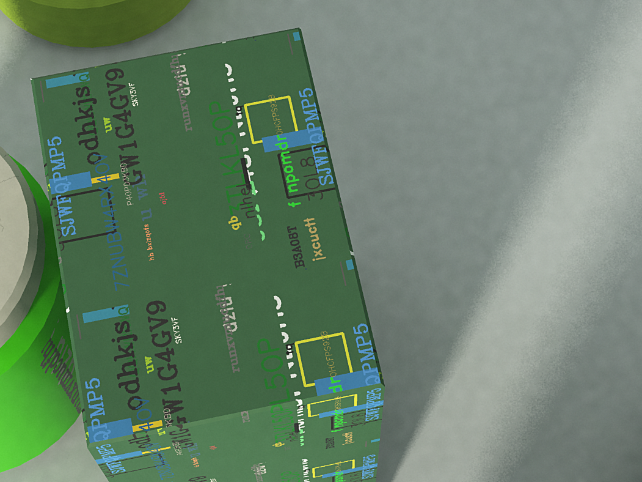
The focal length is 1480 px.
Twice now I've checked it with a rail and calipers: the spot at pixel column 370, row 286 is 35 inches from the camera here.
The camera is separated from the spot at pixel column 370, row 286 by 35 inches.
